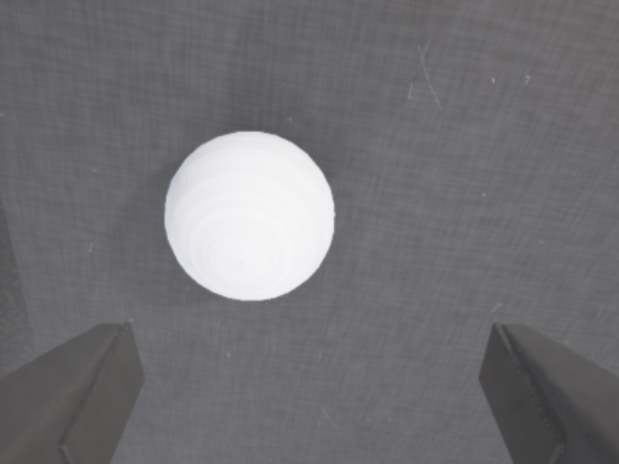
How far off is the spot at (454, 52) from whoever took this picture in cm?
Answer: 18.4
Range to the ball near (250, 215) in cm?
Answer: 15.1
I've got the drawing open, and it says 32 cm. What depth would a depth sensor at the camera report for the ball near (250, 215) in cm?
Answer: 32
